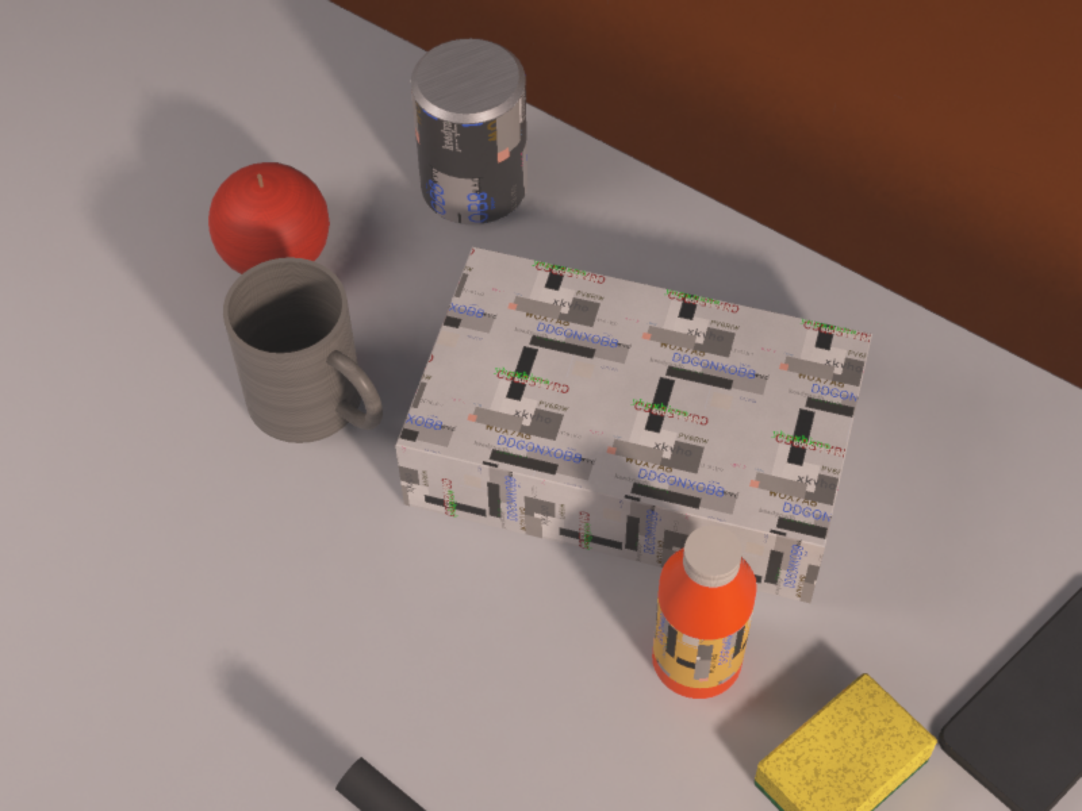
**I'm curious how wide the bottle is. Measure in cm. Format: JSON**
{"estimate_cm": 5.1}

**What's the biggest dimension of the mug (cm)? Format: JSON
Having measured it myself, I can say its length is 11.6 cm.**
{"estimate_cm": 11.6}

